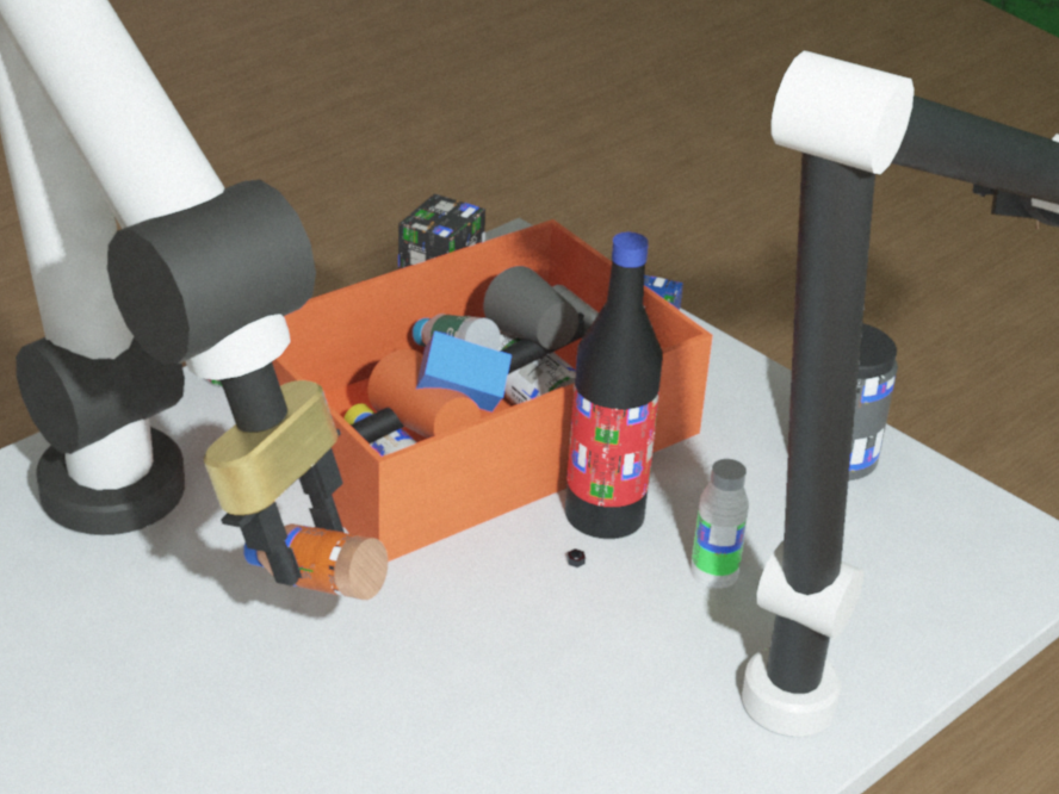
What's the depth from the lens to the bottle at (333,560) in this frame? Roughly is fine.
5 ft

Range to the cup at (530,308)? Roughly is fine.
6 ft

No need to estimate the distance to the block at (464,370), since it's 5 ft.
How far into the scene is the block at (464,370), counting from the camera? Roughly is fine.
5 ft

